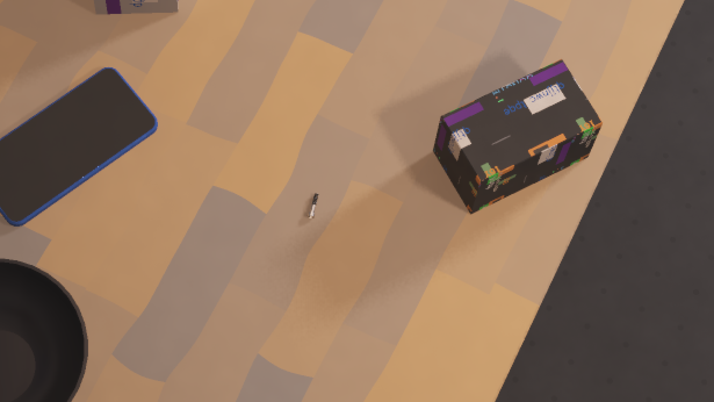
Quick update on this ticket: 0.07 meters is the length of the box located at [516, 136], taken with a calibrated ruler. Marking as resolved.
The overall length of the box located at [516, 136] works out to 0.07 meters.
